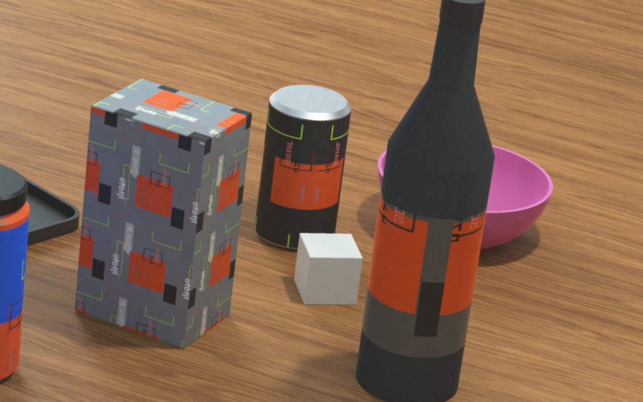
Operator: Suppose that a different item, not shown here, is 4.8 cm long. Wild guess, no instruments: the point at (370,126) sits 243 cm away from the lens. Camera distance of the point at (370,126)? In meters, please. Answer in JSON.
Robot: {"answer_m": 2.14}
